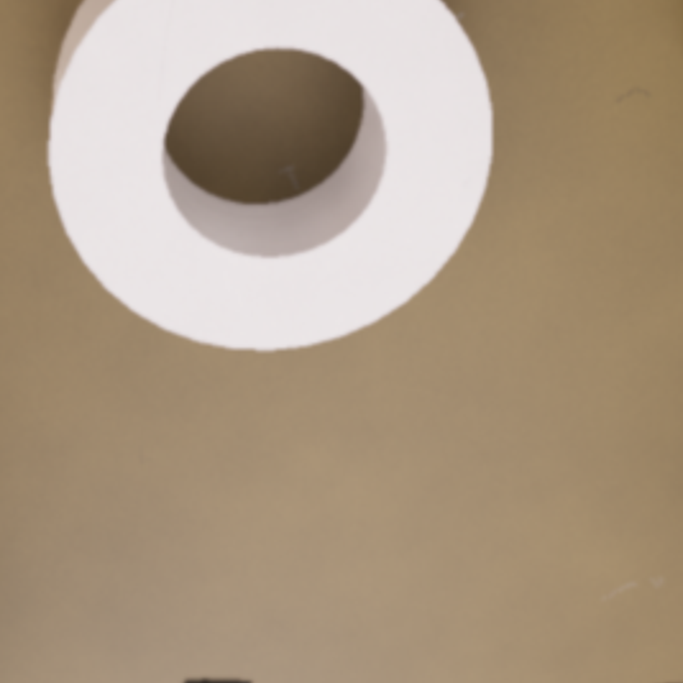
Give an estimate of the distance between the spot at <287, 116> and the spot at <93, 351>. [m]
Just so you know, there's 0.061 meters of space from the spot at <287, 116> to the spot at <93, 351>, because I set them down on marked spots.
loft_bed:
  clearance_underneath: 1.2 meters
0.061 meters
